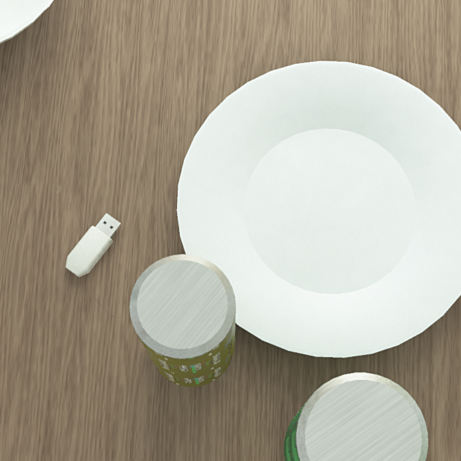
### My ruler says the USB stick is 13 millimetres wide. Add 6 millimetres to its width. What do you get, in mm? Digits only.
19

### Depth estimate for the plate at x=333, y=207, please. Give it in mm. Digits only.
476

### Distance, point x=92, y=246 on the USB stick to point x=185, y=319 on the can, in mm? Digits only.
122

